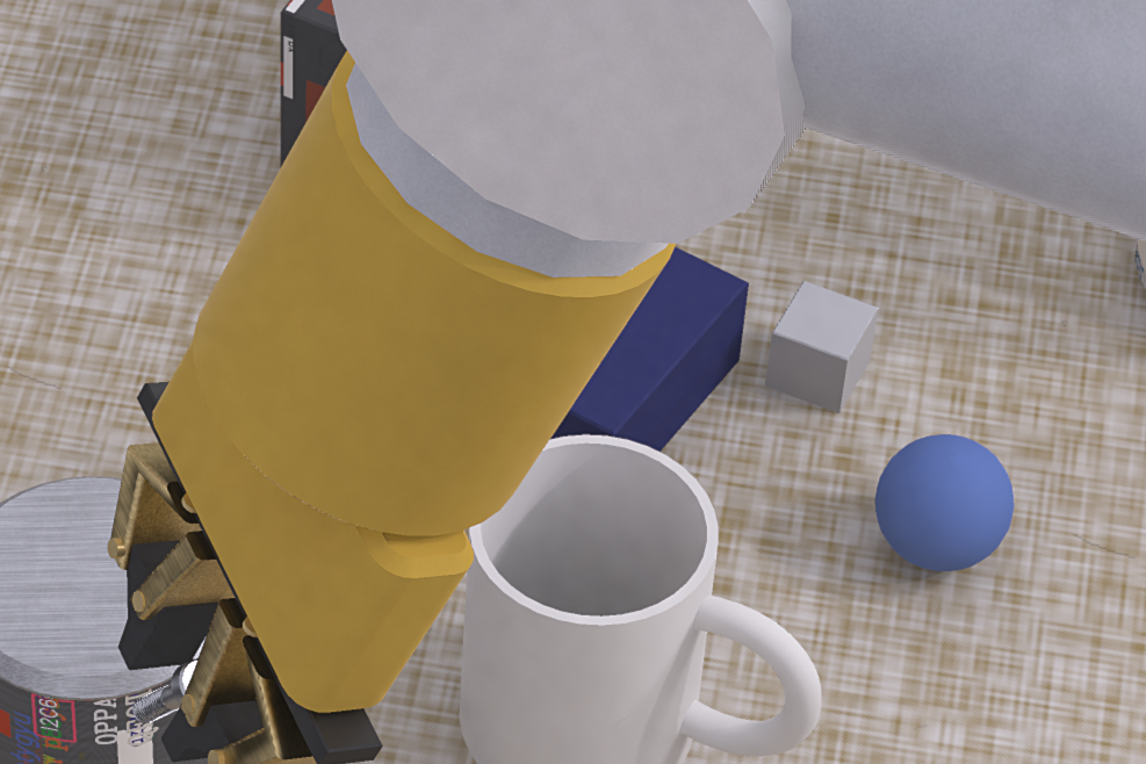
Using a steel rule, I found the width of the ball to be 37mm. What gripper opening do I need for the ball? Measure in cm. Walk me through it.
Real span = 3.7 cm (from the question)
There's nothing to calculate: the width is 3.7 cm.
